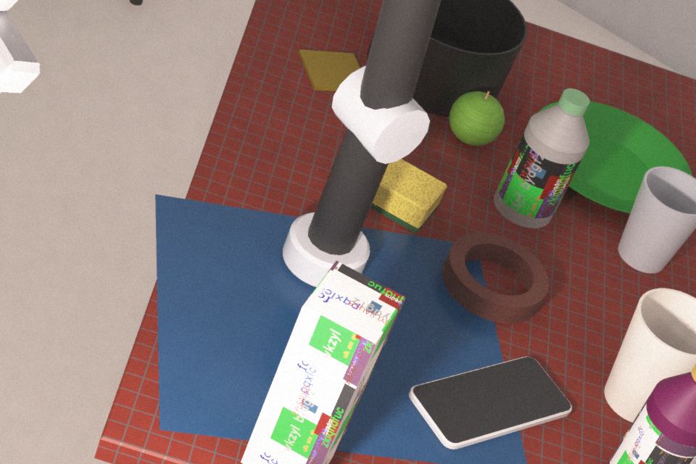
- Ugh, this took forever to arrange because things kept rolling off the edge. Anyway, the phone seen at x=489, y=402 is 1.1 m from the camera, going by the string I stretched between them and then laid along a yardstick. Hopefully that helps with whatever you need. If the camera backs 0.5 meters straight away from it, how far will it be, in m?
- It works out to 1.6 meters.
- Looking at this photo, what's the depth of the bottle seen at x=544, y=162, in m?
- The camera is 1.23 meters from the bottle seen at x=544, y=162.
